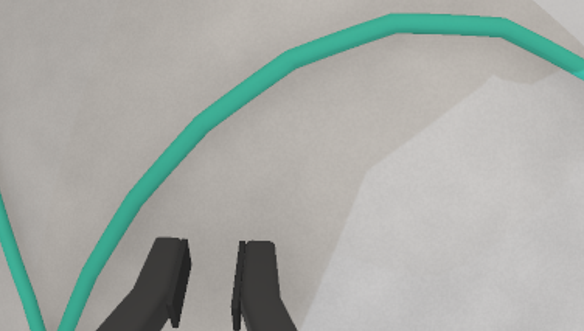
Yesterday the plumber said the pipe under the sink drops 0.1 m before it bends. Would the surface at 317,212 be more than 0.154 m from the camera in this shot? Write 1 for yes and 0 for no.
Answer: 0
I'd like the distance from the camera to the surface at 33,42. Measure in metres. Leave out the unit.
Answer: 0.139
